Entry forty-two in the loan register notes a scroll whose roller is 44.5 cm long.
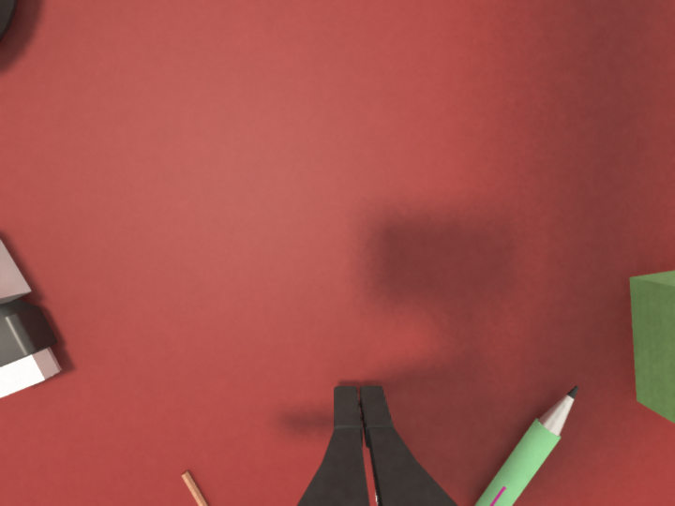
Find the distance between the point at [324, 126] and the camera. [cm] 13 cm
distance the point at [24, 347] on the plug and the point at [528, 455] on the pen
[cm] 21.4 cm
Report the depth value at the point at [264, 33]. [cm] 12.6 cm
